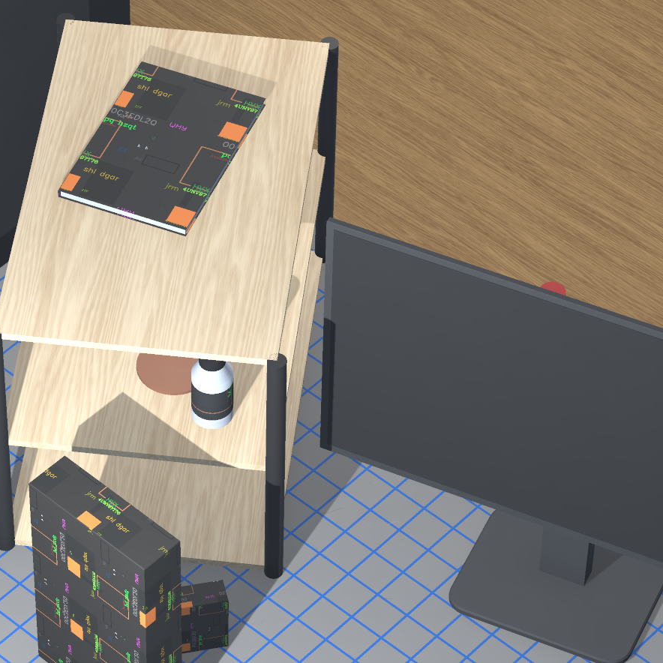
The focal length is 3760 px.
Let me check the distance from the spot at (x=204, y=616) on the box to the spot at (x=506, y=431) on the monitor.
Somewhere around 0.4 m.
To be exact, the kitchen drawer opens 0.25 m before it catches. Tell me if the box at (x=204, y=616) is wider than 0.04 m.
Yes
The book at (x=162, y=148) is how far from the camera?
Maybe 4.27 m.
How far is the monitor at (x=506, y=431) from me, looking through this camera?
It's roughly 4.15 m from the lens.
